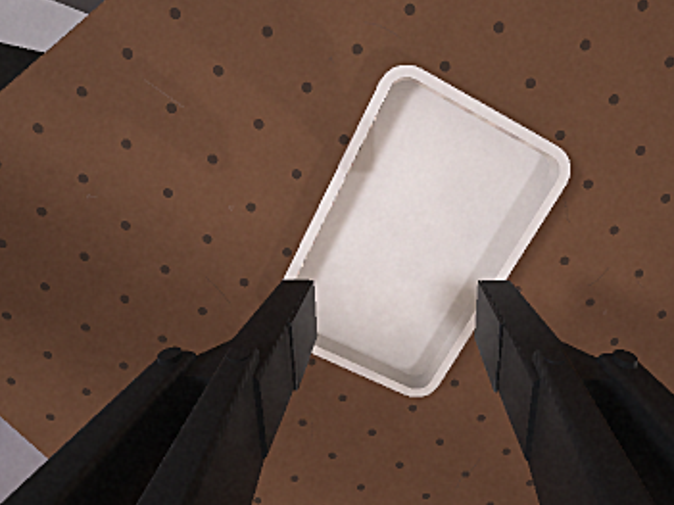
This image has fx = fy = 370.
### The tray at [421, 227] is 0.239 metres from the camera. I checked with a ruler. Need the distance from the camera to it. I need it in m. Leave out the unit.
0.239

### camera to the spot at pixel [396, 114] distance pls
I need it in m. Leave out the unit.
0.218

